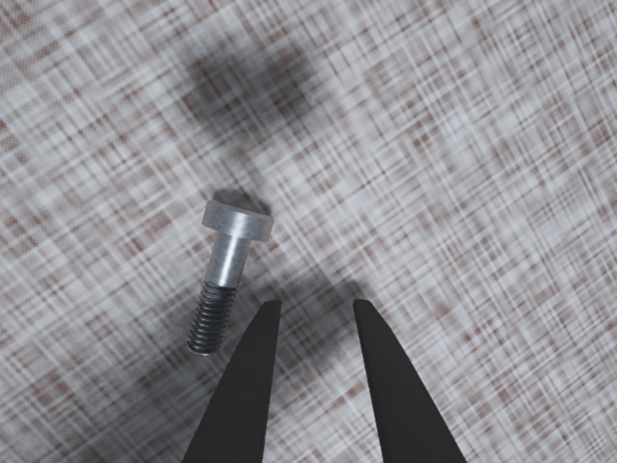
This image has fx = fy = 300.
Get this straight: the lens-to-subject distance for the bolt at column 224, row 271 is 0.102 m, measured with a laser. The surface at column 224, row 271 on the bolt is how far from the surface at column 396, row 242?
0.072 m
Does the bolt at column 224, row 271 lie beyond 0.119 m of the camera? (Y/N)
N
